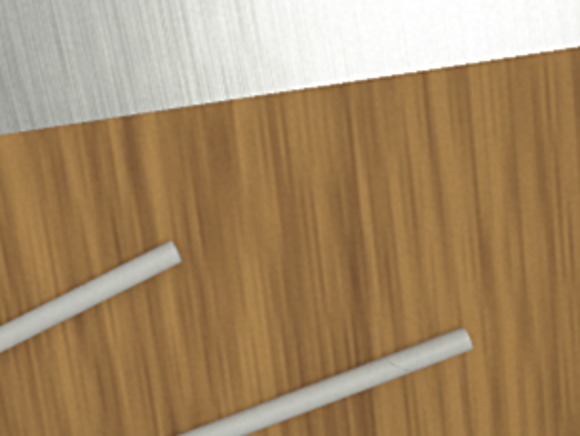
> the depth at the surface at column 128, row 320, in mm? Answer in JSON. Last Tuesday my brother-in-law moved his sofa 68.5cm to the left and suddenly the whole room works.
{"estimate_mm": 228}
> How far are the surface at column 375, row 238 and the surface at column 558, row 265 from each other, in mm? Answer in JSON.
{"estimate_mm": 45}
